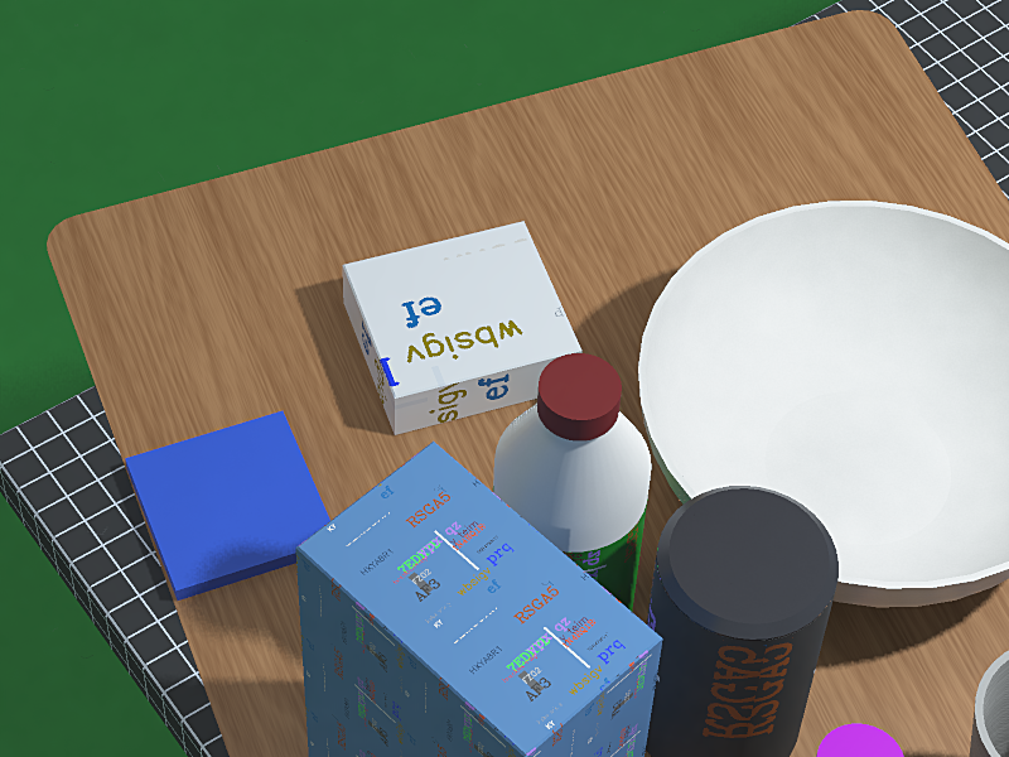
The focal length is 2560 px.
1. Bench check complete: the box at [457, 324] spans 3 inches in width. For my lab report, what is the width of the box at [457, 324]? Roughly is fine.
3 inches
